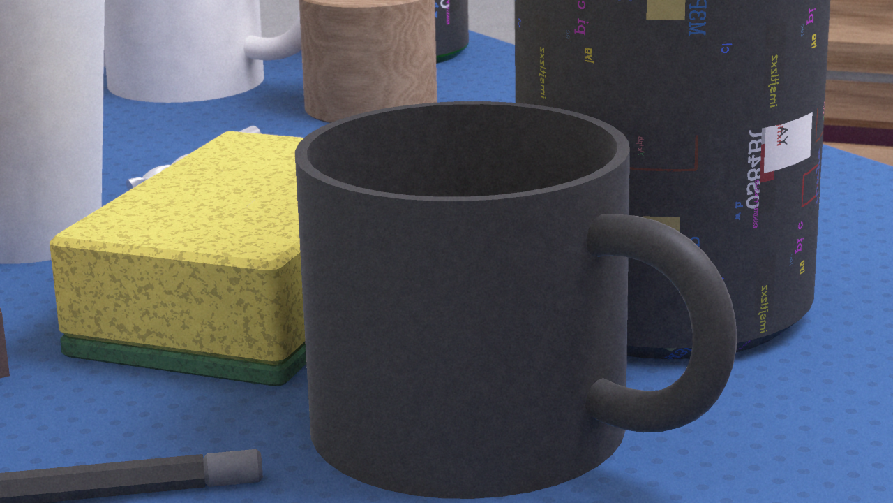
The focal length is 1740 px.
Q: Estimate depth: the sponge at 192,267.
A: 474 millimeters
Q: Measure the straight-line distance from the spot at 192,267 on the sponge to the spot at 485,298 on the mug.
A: 108 millimeters
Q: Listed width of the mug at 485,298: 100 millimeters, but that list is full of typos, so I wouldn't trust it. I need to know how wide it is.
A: 105 millimeters
